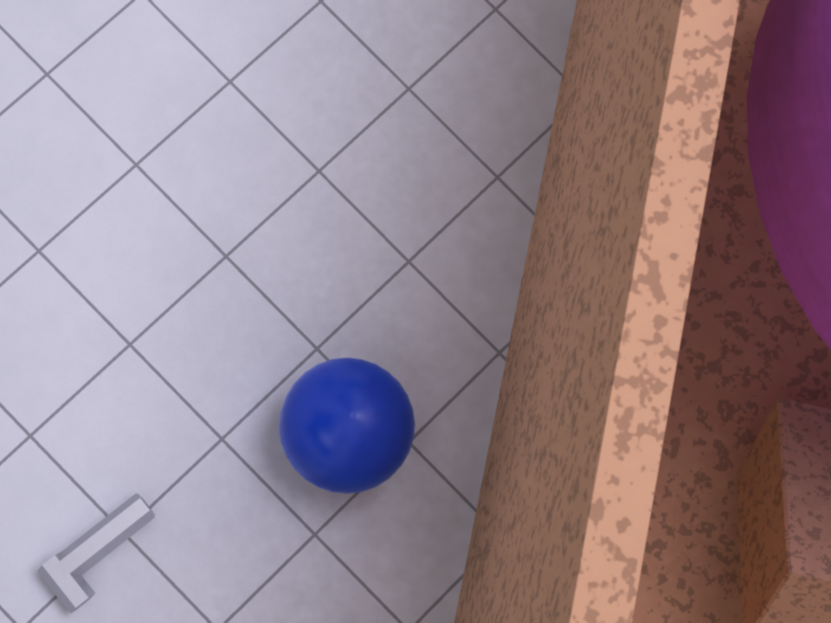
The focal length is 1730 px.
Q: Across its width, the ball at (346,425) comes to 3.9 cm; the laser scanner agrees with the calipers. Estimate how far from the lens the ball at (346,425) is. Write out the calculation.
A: Physical size ~ 3.9 cm (as stated)
Edge pixels: (299, 473), (394, 378)
Size in the image = sqrt((394 - 299)**2 + (473 - 378)**2) = 134 px
Depth = focal length * physical size / size in the image = 1730 * 3.9 / 134 = 50.4 cm
